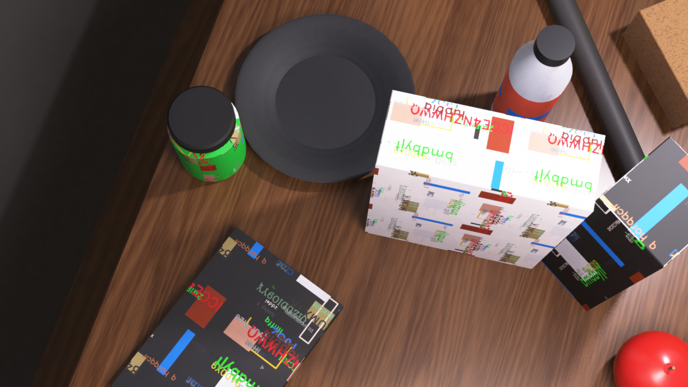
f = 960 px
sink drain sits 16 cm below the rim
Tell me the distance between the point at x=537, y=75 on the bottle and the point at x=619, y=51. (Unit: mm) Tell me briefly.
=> 188 millimeters
